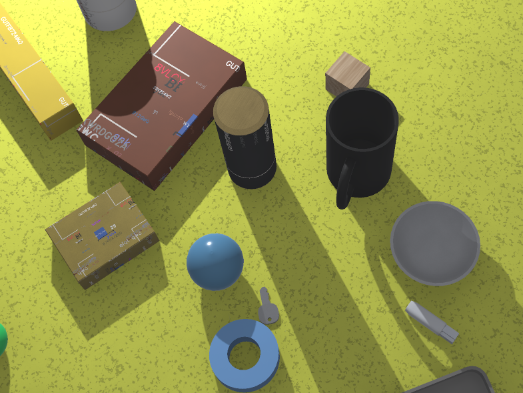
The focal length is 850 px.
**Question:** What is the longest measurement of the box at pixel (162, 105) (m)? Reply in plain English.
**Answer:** around 0.172 meters

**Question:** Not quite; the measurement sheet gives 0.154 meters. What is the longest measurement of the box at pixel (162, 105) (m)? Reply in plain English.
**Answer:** You said it's 0.154 meters.

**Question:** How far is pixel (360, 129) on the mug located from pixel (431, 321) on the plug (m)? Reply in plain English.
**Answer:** I get 0.194 meters.

